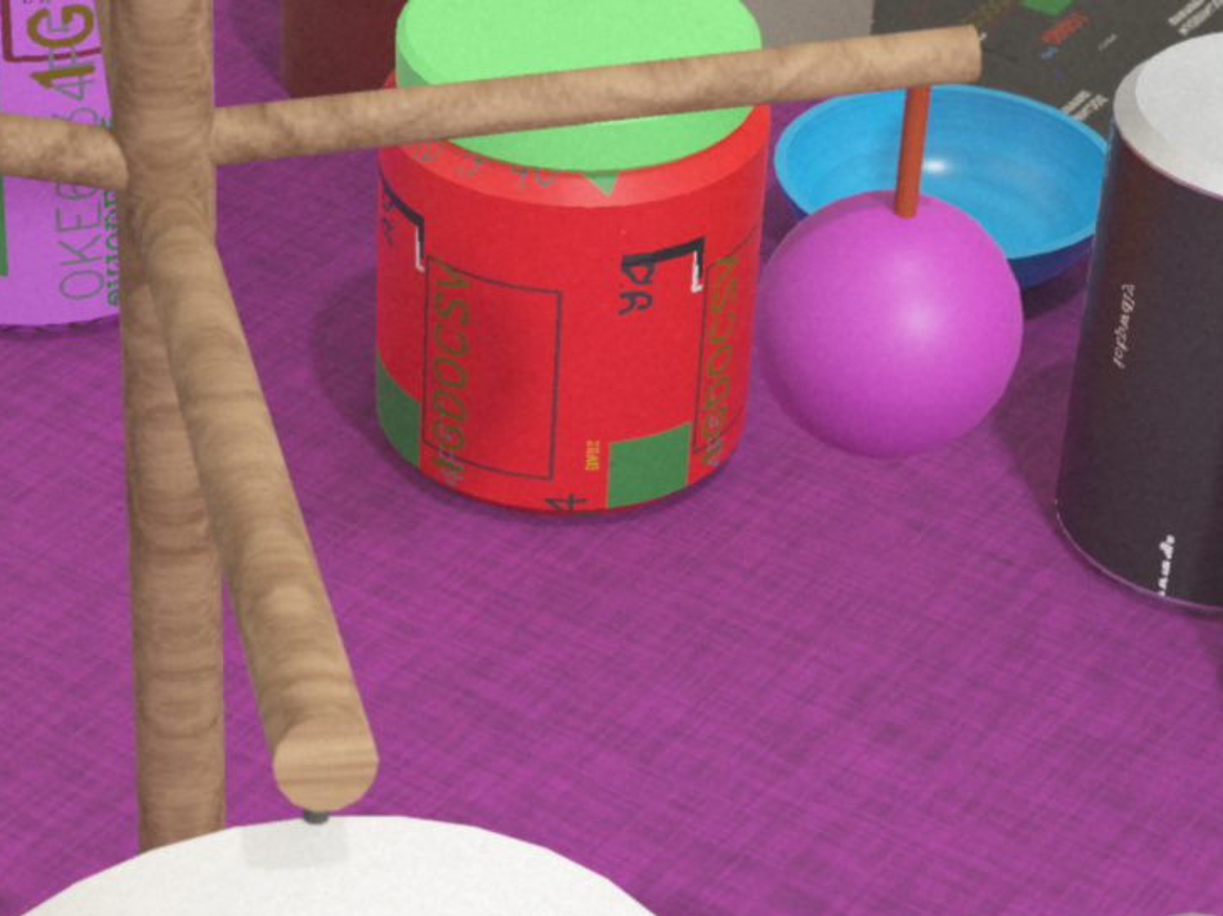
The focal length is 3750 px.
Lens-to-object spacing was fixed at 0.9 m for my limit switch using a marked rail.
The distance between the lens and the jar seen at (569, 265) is 0.81 m.
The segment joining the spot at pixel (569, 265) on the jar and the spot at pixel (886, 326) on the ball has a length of 0.24 m.
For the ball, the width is 0.04 m.
